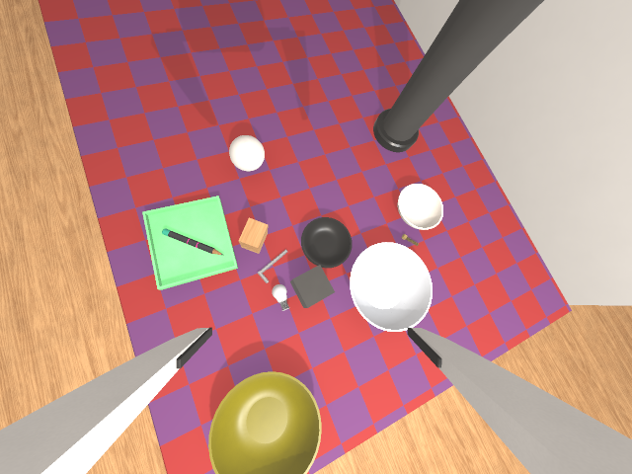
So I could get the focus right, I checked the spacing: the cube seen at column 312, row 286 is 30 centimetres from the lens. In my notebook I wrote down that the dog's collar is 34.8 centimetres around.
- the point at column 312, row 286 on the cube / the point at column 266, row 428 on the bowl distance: 16.3 centimetres.
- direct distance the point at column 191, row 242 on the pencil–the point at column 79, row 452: 28.7 centimetres.
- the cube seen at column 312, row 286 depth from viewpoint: 30 centimetres.
